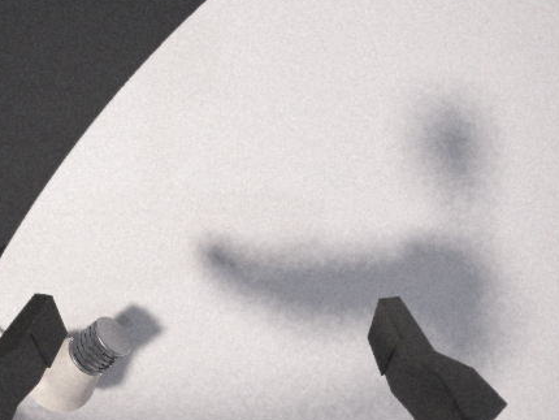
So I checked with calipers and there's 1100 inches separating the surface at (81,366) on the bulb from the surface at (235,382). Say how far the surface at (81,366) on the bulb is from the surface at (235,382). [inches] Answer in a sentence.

I think there's been a mix-up: it looks like 3.7 inches, not 1100 inches.

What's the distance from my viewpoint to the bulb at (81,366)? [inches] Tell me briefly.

Close to 5.8 inches.

